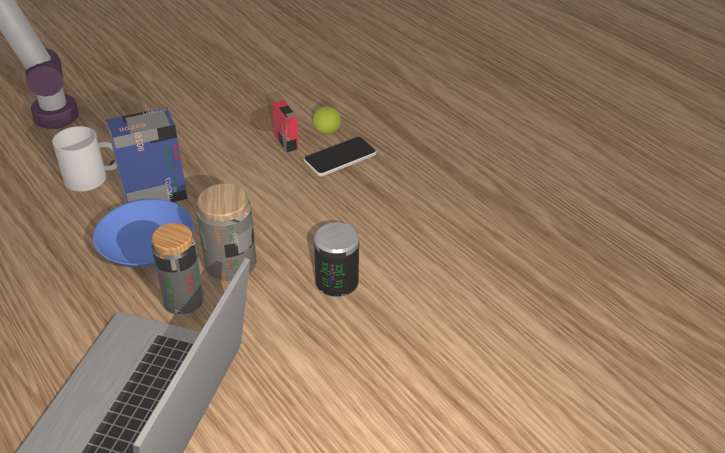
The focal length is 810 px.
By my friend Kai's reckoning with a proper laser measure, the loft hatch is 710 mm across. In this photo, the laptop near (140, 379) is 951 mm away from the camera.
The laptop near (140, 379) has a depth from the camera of 951 mm.
